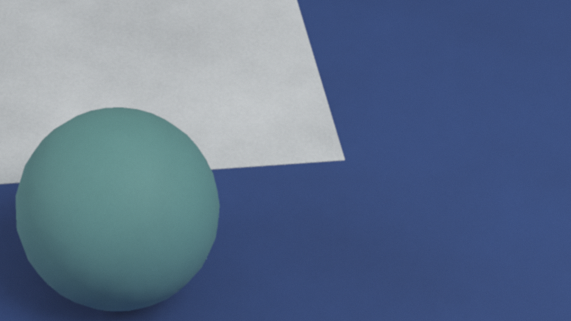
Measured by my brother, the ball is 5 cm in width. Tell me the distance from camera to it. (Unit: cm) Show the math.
Real size ≈ 5.0 cm (given)
Opposite edges: (45, 137), (189, 280)
Size in pixels = √((189 - 45)² + (280 - 137)²) = 203 px
Focal length ≈ 1870 px
Depth = focal length · real size / size in pixels = 1870 · 5.0 / 203 = 46.1 cm
